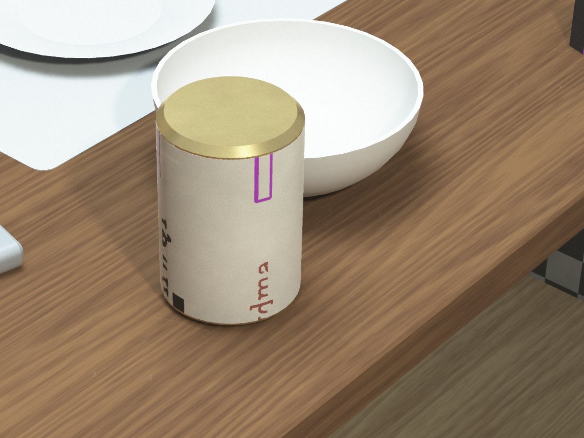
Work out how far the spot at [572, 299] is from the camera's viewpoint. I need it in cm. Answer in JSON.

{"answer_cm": 239.4}

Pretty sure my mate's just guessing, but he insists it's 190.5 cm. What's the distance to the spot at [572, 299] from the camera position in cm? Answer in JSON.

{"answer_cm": 239.4}

